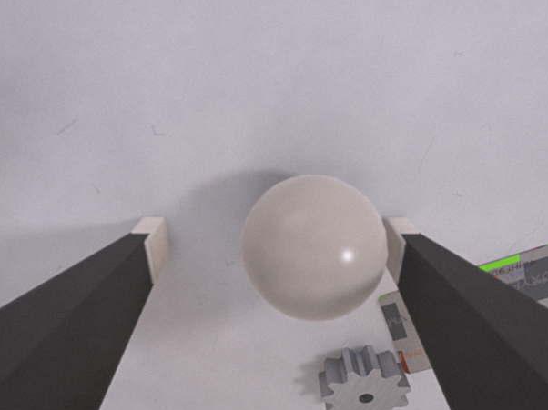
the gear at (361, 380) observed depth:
13.8 cm
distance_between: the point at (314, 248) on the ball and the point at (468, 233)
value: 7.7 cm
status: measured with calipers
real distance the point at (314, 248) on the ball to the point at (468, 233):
7.7 cm
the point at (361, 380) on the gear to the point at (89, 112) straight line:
14.7 cm
